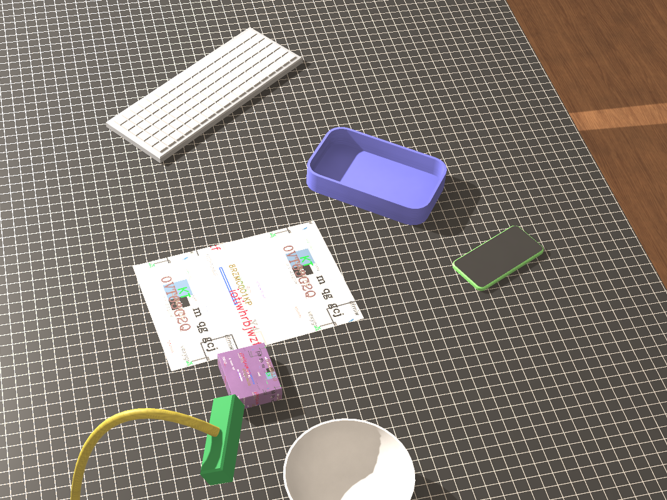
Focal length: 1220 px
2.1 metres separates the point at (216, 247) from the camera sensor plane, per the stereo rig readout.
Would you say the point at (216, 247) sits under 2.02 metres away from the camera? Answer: nope
